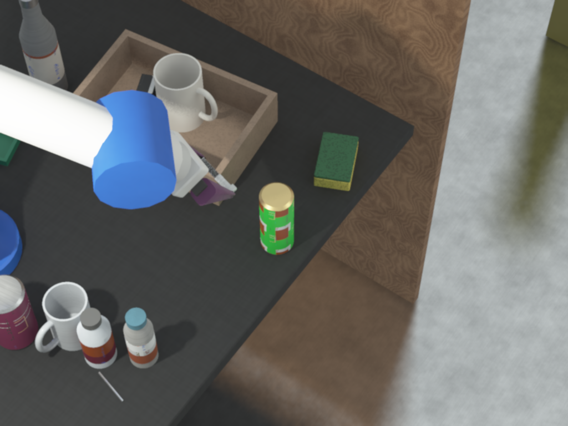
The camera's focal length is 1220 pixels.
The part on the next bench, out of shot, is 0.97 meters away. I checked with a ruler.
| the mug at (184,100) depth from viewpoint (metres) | 2 |
